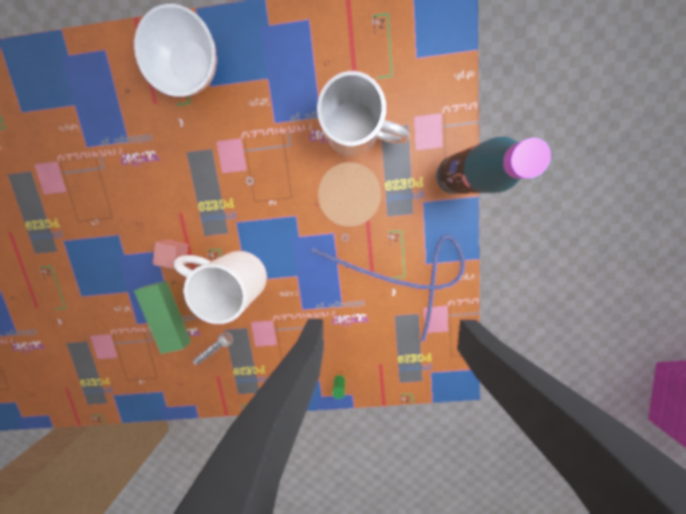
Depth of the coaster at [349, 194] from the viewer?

about 0.398 m

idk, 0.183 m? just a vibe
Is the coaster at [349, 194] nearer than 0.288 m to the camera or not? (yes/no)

no

